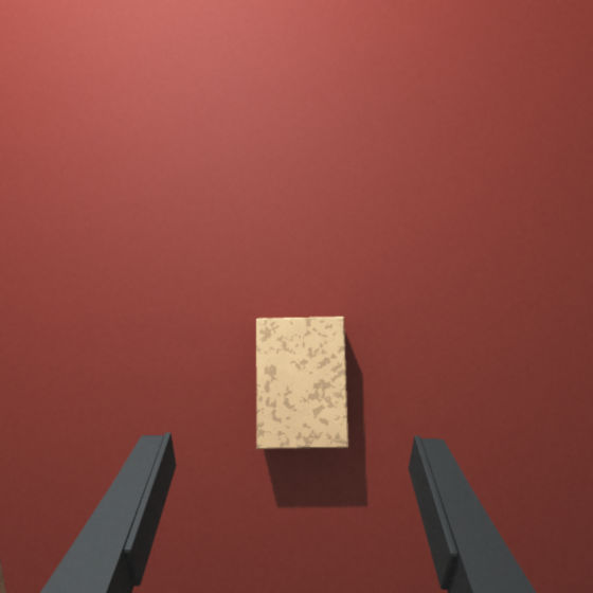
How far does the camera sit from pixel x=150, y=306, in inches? 11.4 inches
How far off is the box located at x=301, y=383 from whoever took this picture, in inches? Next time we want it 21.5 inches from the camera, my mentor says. 10.1 inches
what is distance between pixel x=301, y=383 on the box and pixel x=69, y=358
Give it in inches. 6 inches
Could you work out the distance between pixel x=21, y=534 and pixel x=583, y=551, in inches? 13.4 inches
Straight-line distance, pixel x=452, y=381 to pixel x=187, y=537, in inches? 7.5 inches
